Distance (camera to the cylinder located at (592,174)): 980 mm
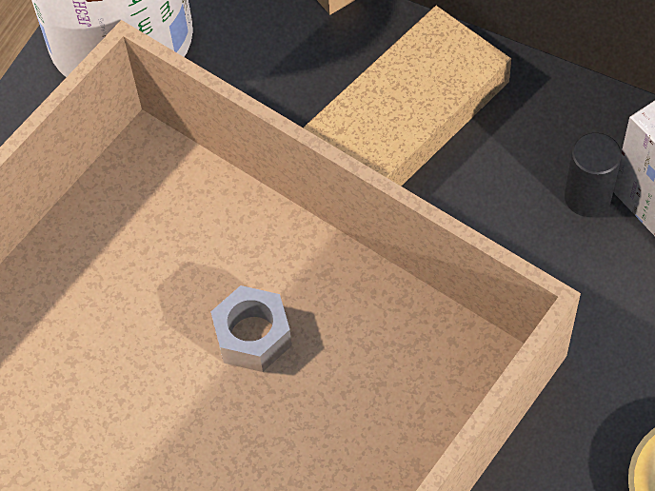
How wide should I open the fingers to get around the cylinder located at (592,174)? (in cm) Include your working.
Distance = 98.0 cm, as given
Endpoints: (569, 169), (615, 179)
Apparent span = sqrt((615 - 569)**2 + (179 - 169)**2) = 47 px
Focal length ~ 1600 px
Physical span = distance * apparent span / focal length = 98.0 * 47 / 1600 = 2.9 cm
